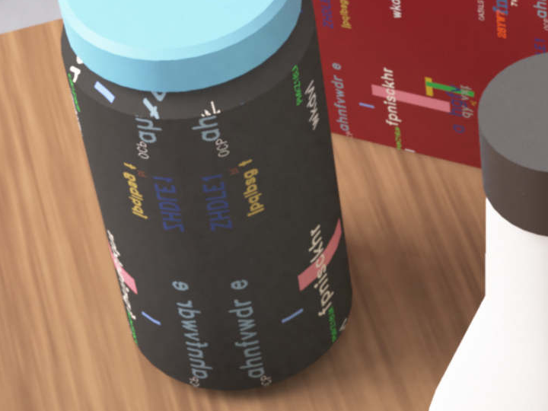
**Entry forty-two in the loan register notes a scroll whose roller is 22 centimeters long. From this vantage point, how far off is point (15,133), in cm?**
roughly 74.8 centimeters

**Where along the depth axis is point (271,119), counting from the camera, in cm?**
roughly 58.8 centimeters

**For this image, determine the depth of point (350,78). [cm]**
roughly 70.8 centimeters

